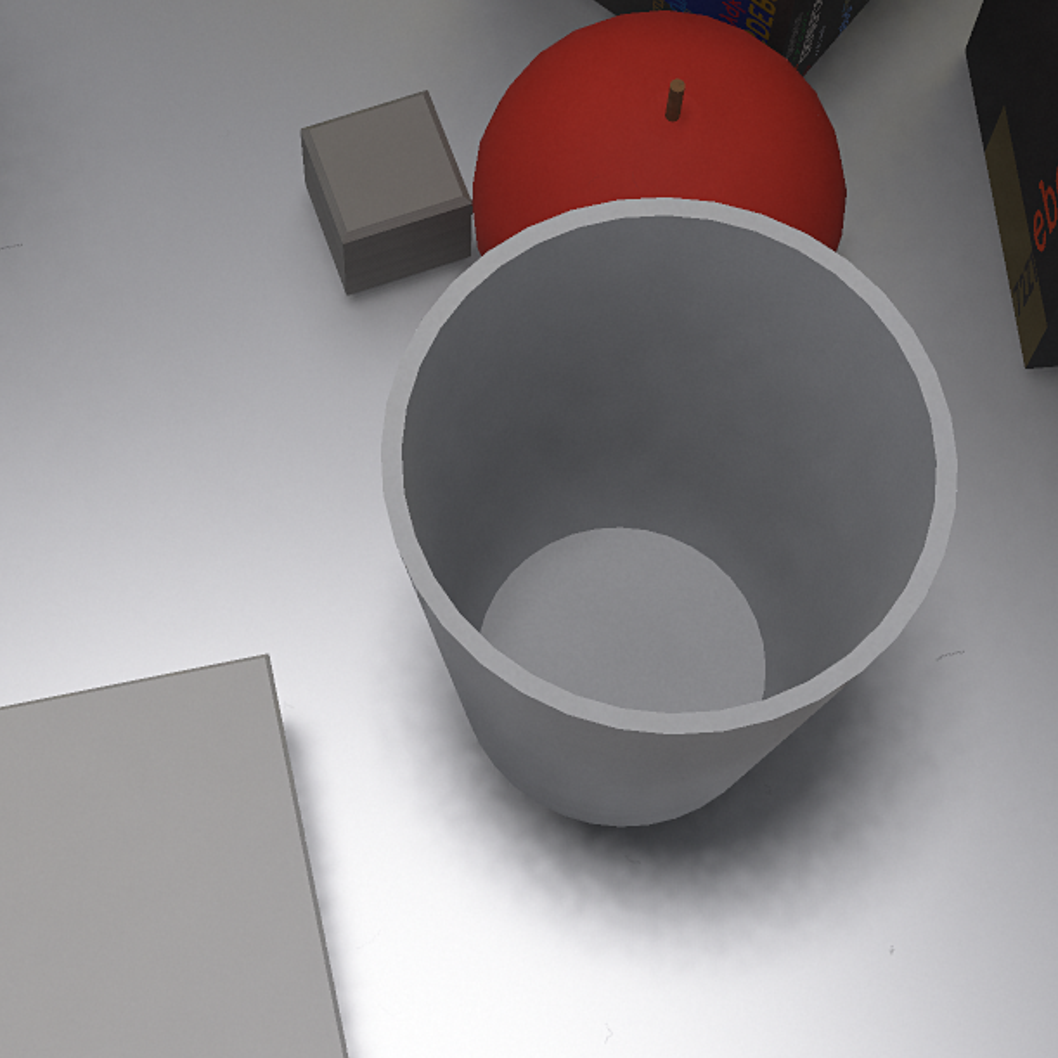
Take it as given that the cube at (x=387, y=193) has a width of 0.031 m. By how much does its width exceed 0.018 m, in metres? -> That comes to 0.013 m.
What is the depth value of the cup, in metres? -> The z-distance from the camera to the cup is 0.53 m.
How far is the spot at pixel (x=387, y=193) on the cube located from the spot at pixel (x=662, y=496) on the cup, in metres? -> The distance from the spot at pixel (x=387, y=193) on the cube to the spot at pixel (x=662, y=496) on the cup is 0.085 m.
